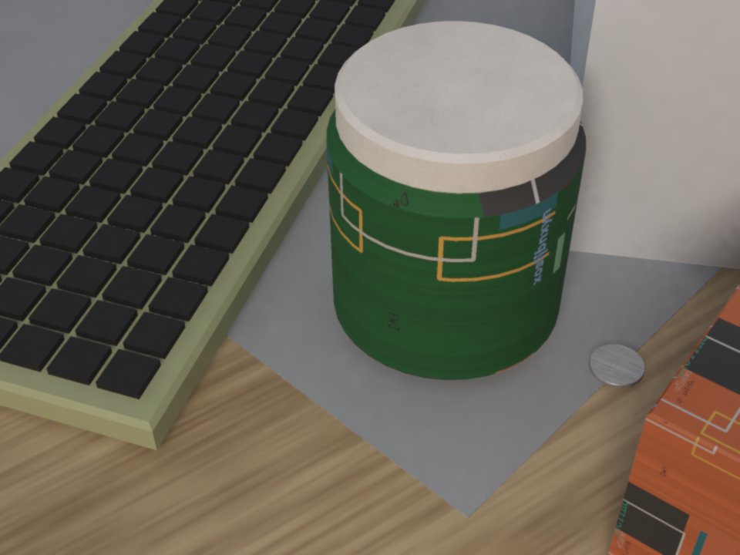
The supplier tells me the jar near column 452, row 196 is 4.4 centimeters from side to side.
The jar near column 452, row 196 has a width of 4.4 centimeters.
